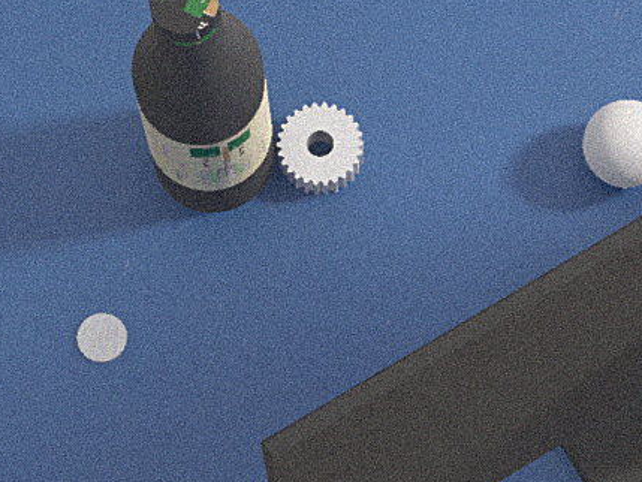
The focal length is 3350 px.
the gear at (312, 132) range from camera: 5.4 feet
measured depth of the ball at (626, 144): 5.3 feet
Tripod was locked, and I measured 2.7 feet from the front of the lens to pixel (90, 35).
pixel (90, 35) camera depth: 2.7 feet
